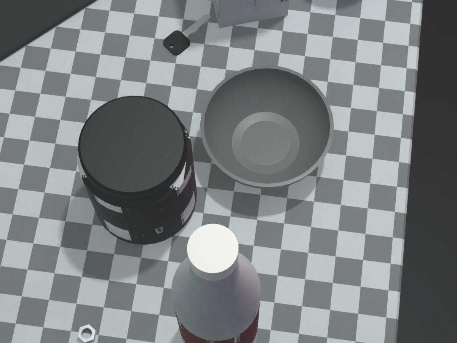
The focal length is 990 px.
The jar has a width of 8.4 centimeters.
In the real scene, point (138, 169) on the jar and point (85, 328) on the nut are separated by 15.2 centimeters, point to point.
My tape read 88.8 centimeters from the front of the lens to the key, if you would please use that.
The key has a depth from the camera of 88.8 centimeters.
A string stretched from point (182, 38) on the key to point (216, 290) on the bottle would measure 34.2 centimeters.
